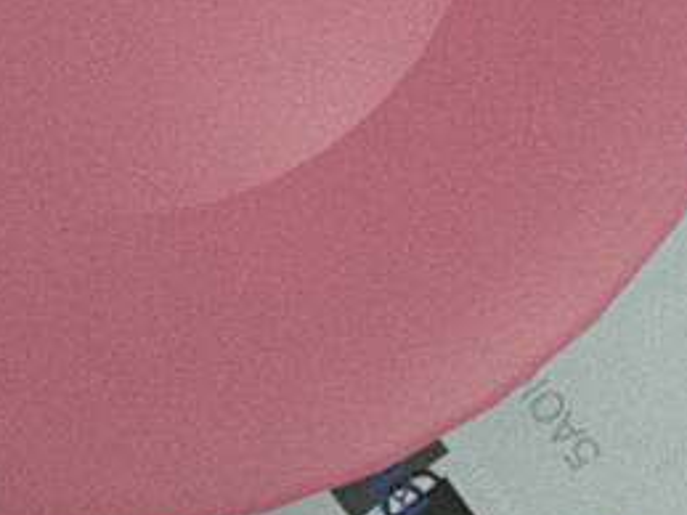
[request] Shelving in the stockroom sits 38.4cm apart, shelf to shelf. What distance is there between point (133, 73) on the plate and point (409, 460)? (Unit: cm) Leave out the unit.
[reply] 9
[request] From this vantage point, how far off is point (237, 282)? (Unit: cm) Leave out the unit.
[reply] 16.3
